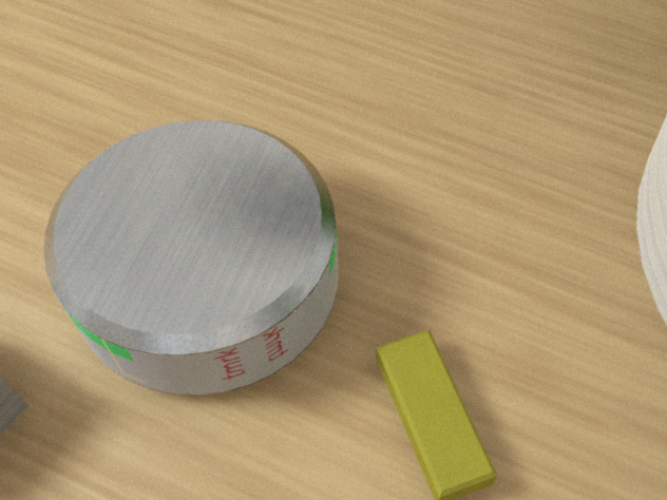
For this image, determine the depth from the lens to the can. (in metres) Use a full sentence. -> The range from the camera to the can is 0.217 meters.
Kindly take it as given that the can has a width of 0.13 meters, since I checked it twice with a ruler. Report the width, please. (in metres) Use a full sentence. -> The span of the can from edge to edge is 0.13 meters.
